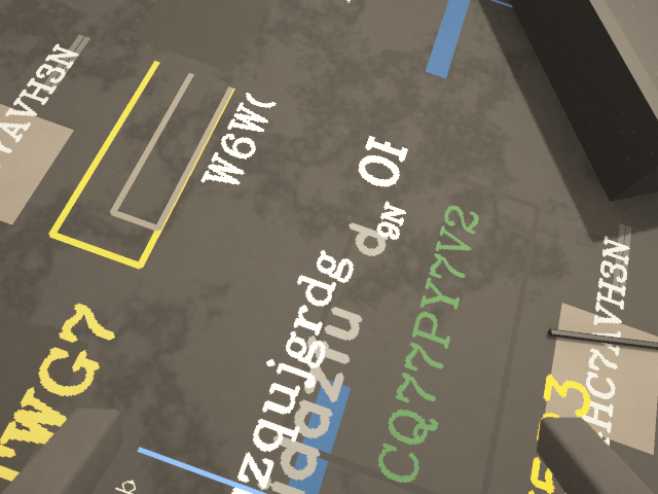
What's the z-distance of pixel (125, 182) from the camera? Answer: 22.8 centimetres
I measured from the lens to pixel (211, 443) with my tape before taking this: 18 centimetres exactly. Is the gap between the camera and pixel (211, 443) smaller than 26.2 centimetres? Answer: yes
